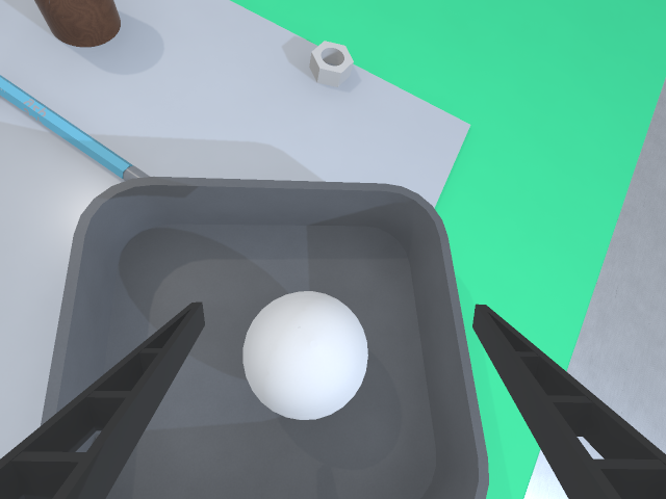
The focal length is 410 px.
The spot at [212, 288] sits 218 millimetres from the camera.
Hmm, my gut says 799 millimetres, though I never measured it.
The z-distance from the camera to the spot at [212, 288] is 218 millimetres.
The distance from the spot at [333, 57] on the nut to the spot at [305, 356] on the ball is 221 millimetres.
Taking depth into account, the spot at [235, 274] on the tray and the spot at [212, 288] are 14 millimetres apart.
